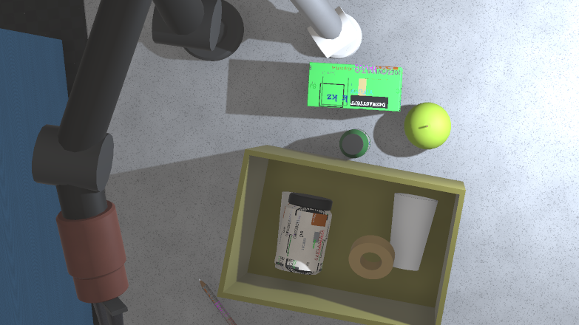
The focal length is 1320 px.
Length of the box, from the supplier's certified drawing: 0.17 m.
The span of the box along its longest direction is 0.17 m.
